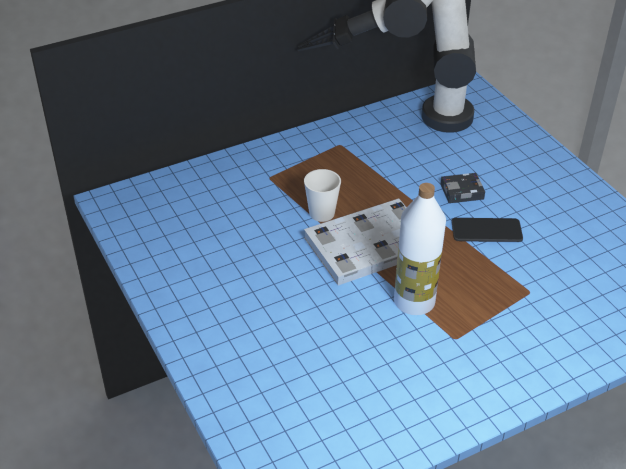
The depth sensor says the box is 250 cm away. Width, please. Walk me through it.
Distance ≈ 250.0 cm (your figure)
Opposite edges: (443, 190), (482, 185)
Size in pixels = sqrt((482 - 443)^2 + (190 - 185)^2) = 39 px
Focal length ≈ 970 px
Physical size = distance * size in pixels / focal length = 250.0 * 39 / 970 = 10.1 cm
